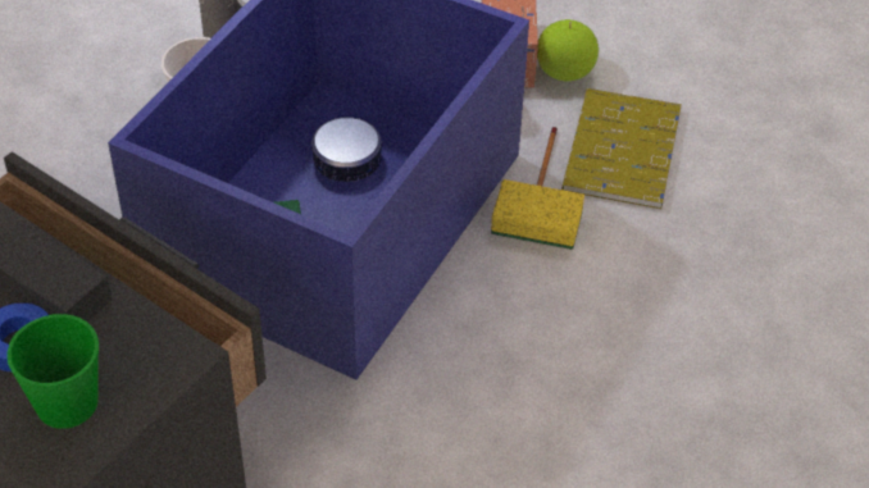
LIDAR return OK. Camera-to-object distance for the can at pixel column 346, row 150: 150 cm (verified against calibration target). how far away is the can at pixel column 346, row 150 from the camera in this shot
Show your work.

Distance from the camera = 150.0 cm (your figure)
There's nothing to calculate: the depth is 150.0 cm.
